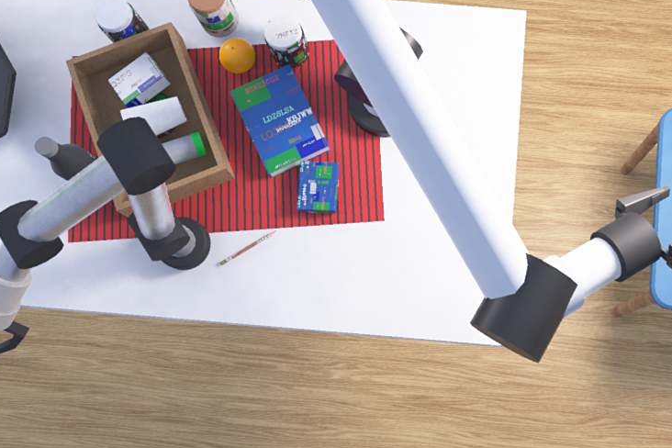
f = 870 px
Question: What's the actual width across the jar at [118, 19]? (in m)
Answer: 0.07 m.

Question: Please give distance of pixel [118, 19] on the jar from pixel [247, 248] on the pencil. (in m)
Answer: 0.47 m.

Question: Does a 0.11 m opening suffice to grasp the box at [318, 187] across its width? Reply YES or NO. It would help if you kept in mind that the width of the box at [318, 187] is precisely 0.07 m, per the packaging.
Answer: YES.

